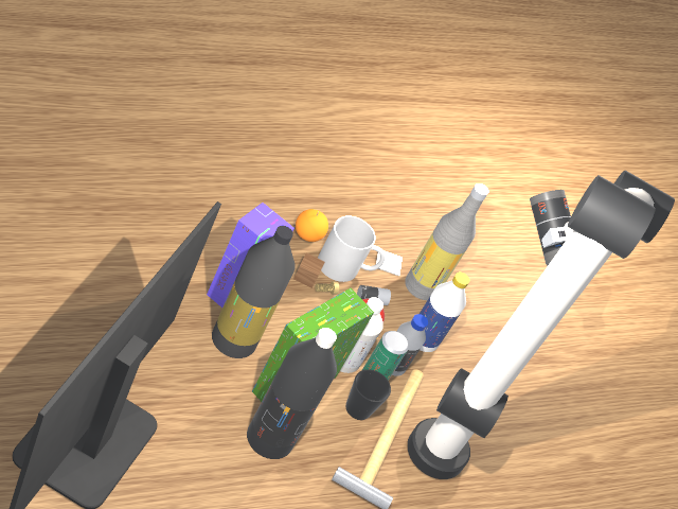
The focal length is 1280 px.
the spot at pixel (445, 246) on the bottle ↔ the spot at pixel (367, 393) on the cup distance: 0.34 m
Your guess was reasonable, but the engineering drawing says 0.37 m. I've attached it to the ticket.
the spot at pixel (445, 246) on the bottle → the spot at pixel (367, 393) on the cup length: 0.37 m
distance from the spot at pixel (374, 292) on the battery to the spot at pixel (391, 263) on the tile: 0.14 m
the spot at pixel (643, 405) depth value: 2.87 m
